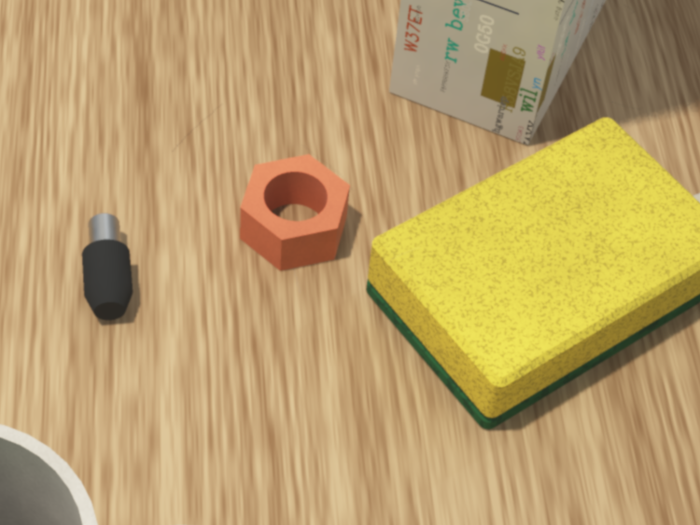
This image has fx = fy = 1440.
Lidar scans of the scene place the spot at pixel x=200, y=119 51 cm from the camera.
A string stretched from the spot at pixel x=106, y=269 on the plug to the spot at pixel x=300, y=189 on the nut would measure 7 cm.
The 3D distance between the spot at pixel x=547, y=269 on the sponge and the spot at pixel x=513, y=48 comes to 8 cm.
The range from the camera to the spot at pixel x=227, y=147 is 50 cm.
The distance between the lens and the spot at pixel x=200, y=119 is 51 cm.
